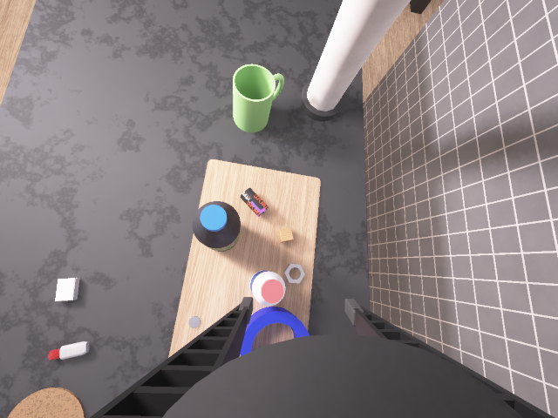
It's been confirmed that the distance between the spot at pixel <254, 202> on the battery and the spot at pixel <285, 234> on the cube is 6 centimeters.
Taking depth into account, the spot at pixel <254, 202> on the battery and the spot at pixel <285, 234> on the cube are 6 centimeters apart.
